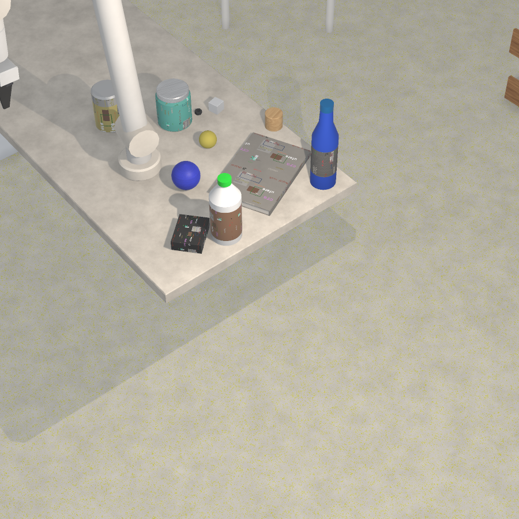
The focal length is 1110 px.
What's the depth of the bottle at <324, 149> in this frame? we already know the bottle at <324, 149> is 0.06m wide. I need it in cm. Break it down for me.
Physical span = 6.0 cm (your figure)
Edge pixels: (311, 143), (338, 144)
Apparent span = √((338 − 311)² + (144 − 143)²) = 27 px
Distance = focal length × physical span ÷ apparent span = 1110 × 6.0 ÷ 27 = 246.7 cm
